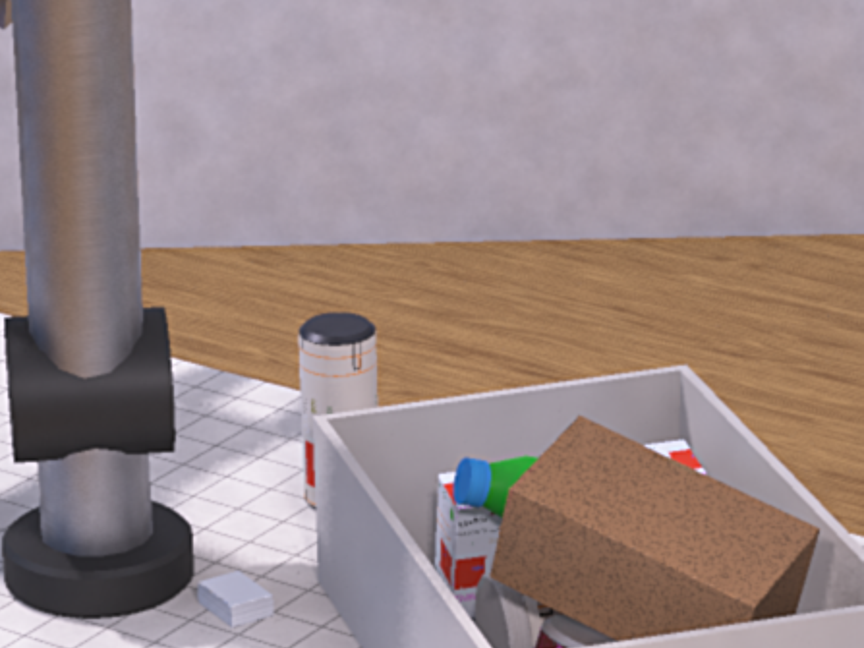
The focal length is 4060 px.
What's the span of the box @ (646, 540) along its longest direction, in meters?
0.18
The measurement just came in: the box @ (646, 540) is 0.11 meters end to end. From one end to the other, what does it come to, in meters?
0.11
